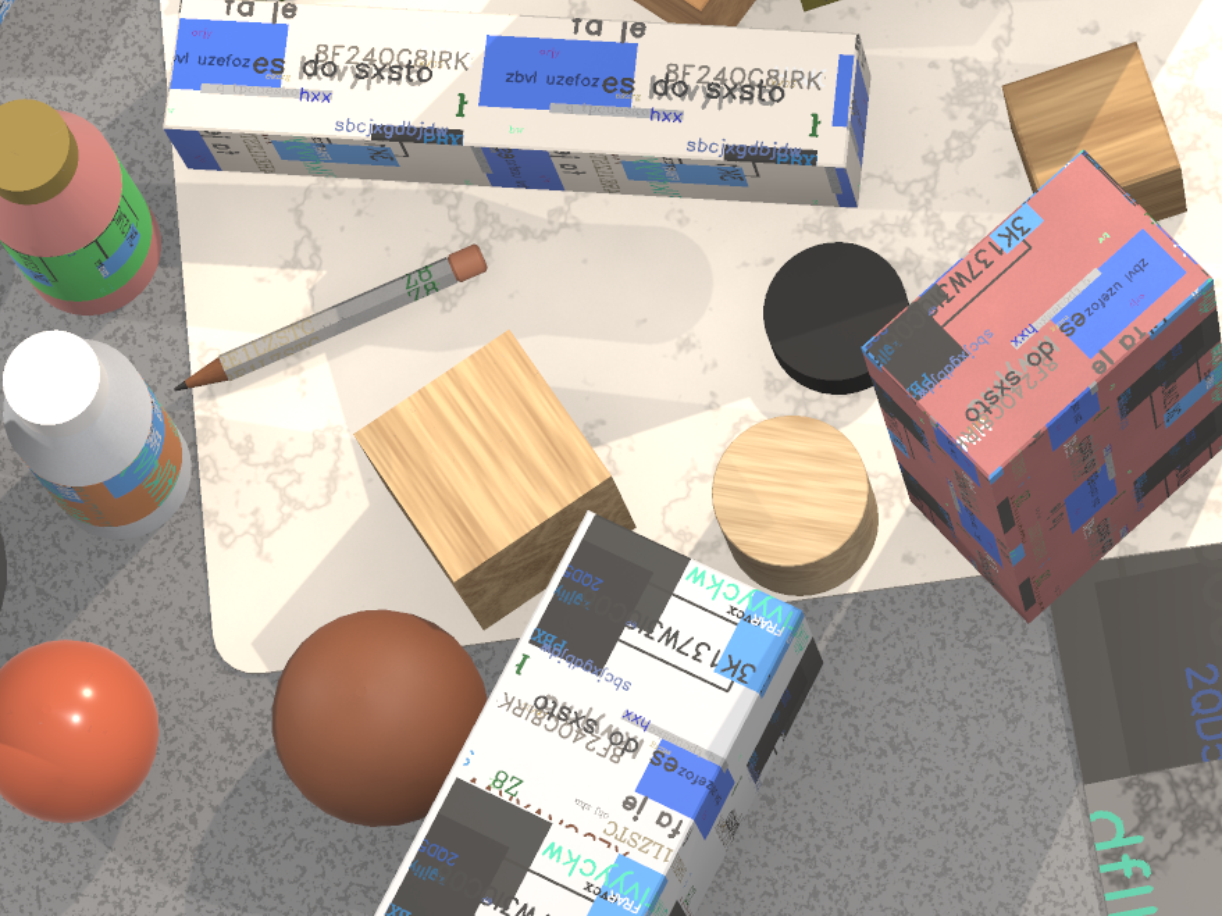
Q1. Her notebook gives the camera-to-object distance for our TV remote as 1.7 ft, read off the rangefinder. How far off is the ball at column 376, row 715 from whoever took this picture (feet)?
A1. approx. 6 ft

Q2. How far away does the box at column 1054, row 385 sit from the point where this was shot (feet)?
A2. approx. 5.7 ft

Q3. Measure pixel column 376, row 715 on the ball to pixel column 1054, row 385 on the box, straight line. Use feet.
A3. approx. 0.8 ft

